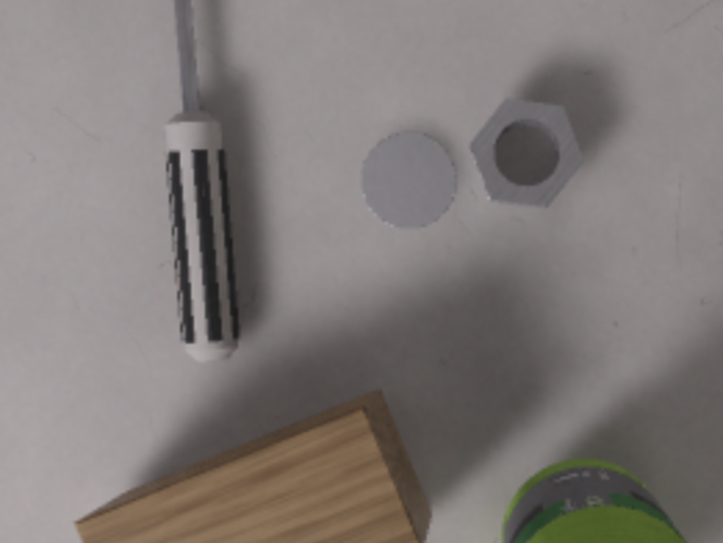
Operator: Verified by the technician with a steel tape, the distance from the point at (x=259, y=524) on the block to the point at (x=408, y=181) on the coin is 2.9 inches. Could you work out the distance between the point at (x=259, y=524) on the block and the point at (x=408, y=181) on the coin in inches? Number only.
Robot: 2.9
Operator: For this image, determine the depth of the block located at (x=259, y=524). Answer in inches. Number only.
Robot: 8.7
